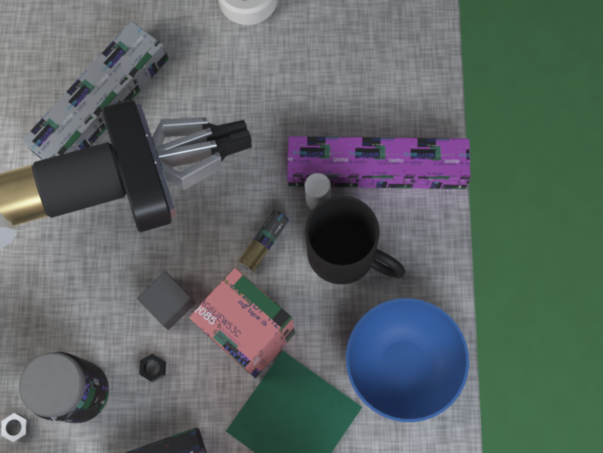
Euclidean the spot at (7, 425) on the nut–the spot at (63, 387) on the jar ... 0.132 m
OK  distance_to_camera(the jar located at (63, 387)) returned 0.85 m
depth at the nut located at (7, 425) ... 0.938 m
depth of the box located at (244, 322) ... 0.847 m
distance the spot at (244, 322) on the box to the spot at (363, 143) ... 0.253 m
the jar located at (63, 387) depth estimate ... 0.85 m
